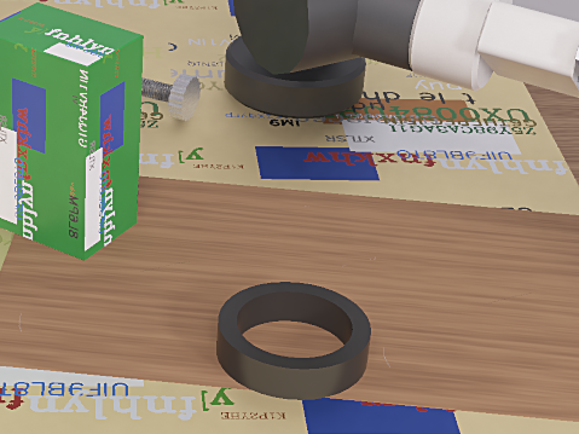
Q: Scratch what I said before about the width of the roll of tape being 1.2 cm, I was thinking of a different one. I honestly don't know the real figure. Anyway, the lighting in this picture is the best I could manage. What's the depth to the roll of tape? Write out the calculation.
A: Real span ≈ 9.7 cm
Endpoints: (217, 331), (367, 350)
Apparent span = √((367 - 217)² + (350 - 331)²) = 151 px
Focal length ≈ 1570 px
Depth = focal length · real span / apparent span = 1570 · 9.7 / 151 = 100.9 cm
